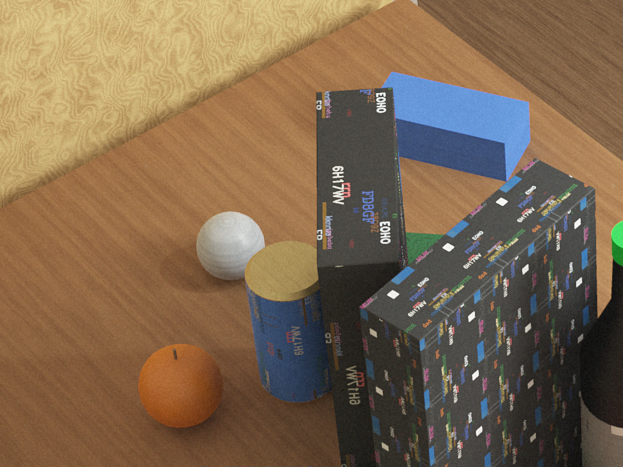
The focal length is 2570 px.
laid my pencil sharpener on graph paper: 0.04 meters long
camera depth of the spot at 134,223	2.21 meters
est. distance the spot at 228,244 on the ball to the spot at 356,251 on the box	0.35 meters
